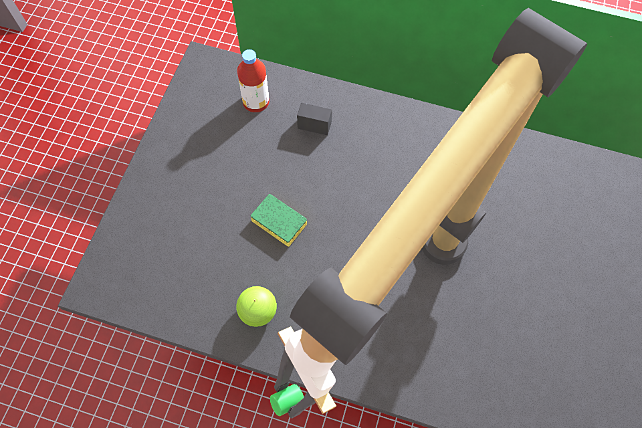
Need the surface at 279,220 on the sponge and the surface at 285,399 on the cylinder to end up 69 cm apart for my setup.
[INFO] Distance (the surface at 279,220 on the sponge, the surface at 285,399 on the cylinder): 52.8 cm
